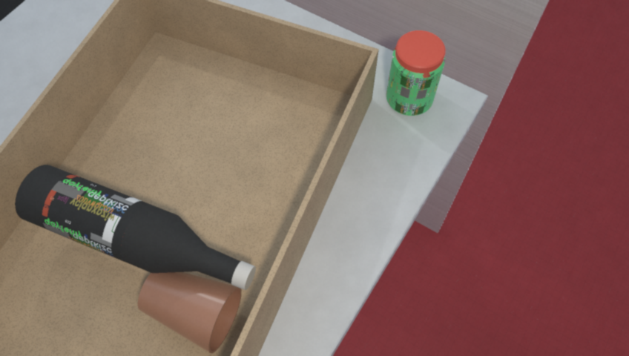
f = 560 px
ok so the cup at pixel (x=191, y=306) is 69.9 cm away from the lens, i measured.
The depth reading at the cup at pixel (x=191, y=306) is 69.9 cm.
